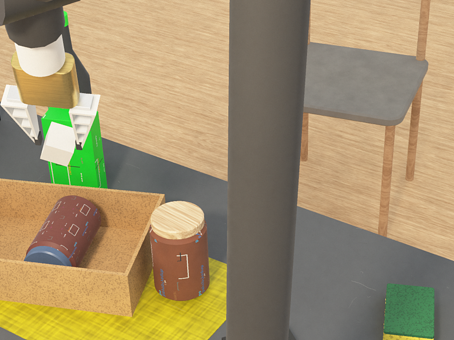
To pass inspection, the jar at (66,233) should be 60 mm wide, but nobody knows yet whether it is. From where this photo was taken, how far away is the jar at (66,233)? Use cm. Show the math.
Actual span ≈ 7.6 cm
Edge pixels: (43, 223), (88, 247)
Span in the image = sqrt((88 - 43)^2 + (247 - 223)^2) = 51 px
Focal length ≈ 940 px
Depth = focal length * actual span / span in the image = 940 * 7.6 / 51 = 140.1 cm
